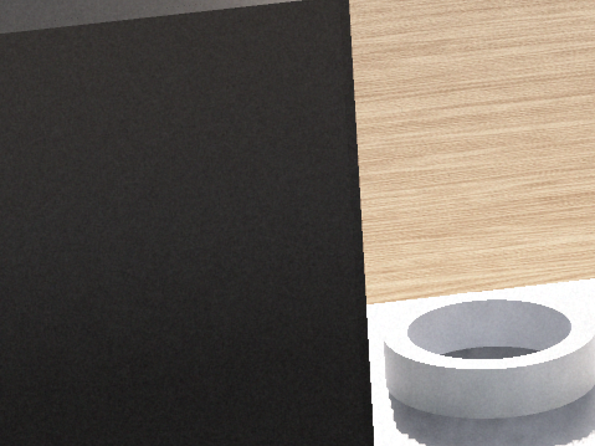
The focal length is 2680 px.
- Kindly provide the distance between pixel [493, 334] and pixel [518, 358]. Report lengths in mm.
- 79mm
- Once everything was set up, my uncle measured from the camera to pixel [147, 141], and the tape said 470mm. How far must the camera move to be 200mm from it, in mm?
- 270mm
